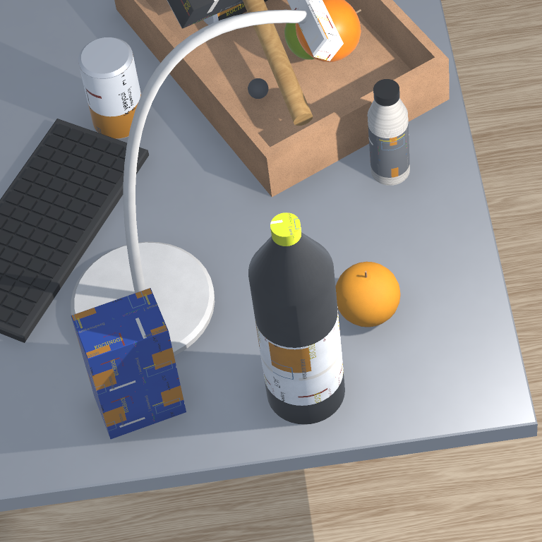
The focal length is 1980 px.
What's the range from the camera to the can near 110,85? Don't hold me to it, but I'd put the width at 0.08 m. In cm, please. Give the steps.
Real size ≈ 6.6 cm
Opposite edges: (85, 93), (138, 82)
Size in the image = sqrt((138 - 85)^2 + (93 - 82)^2) = 54 px
Depth = focal length * real size / size in the image = 1980 * 6.6 / 54 = 242.0 cm
